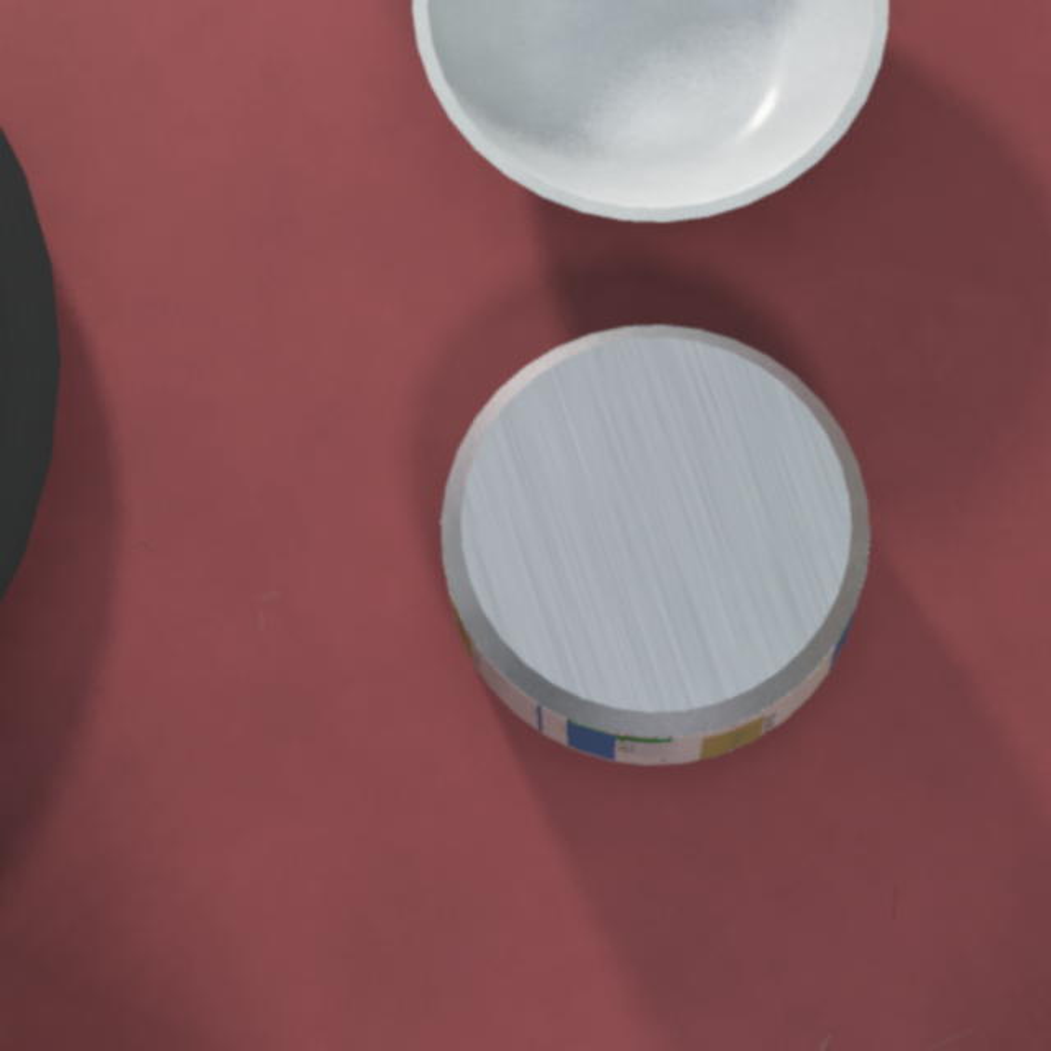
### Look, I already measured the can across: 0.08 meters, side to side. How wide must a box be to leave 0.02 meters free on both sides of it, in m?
That comes to 0.12 meters.

